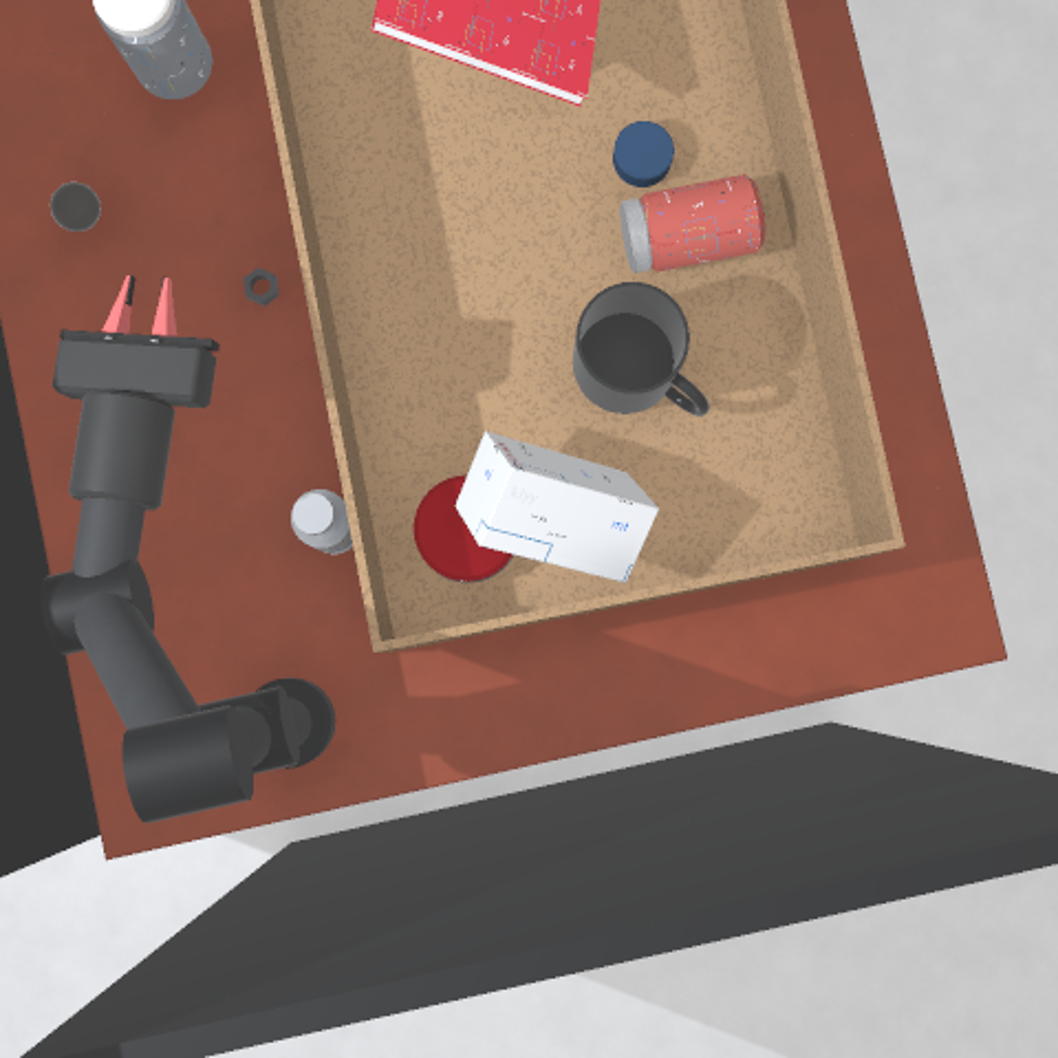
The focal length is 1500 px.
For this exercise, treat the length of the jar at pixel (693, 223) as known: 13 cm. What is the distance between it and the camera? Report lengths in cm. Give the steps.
Physical size = 13.0 cm (your figure)
Endpoints: (625, 237), (761, 211)
Apparent size = sqrt((761 - 625)**2 + (237 - 211)**2) = 138 px
Distance from the camera = focal length * physical size / apparent size = 1500 * 13.0 / 138 = 141.3 cm
